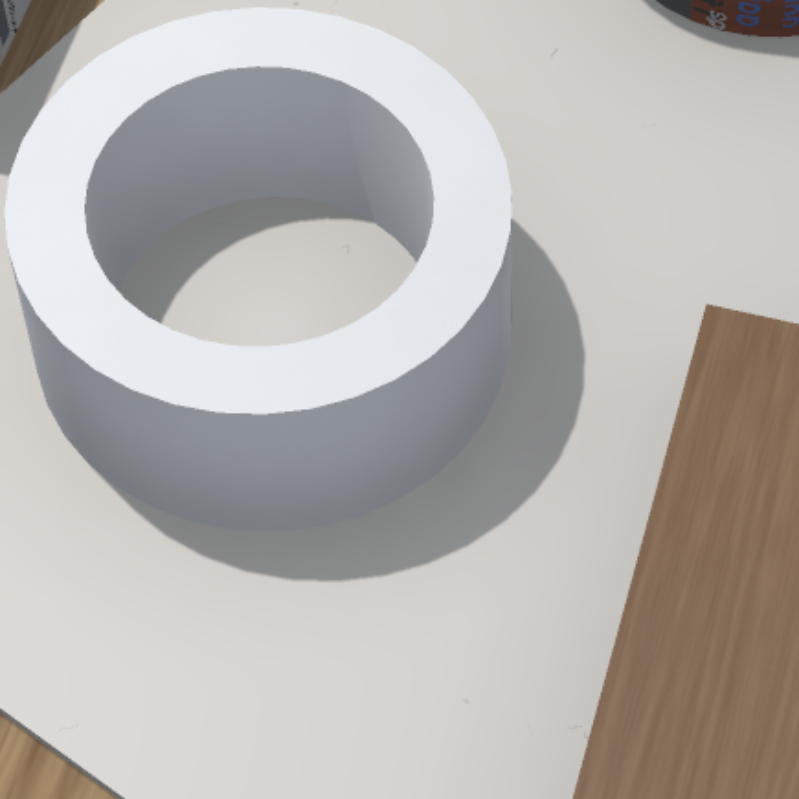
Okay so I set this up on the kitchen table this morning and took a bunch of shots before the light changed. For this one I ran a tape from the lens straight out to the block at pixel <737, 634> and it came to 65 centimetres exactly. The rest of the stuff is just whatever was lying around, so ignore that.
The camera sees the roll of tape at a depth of 71.1 centimetres.
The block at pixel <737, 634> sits 65 centimetres from the camera.
